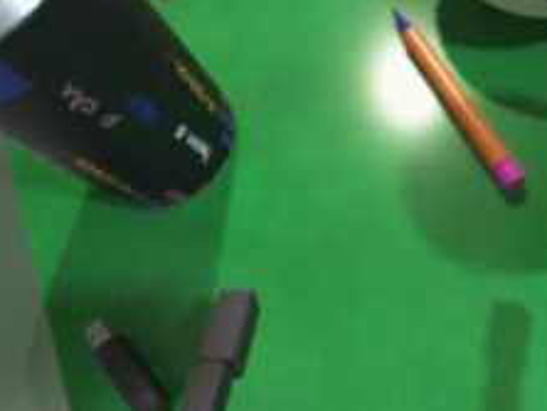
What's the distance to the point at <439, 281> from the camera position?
175 millimetres.
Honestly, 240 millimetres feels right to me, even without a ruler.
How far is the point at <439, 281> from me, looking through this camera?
175 millimetres.
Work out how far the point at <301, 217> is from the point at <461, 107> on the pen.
88 millimetres.
